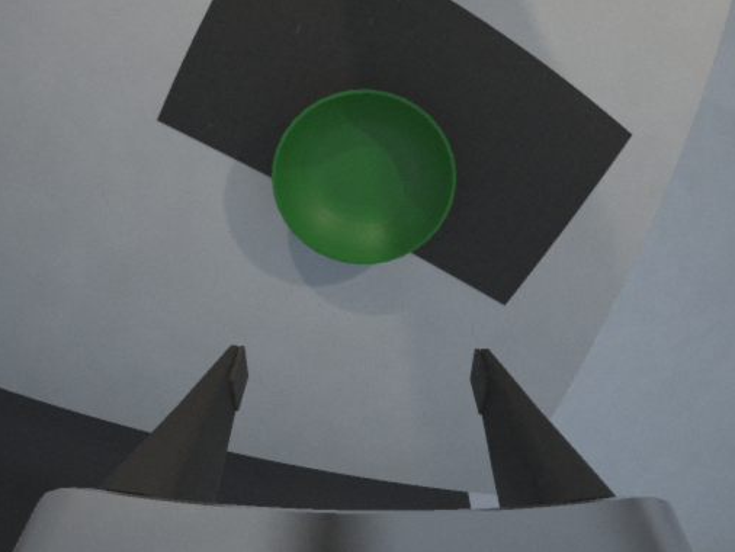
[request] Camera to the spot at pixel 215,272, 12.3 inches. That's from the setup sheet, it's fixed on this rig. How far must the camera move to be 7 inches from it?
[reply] 5.3 inches
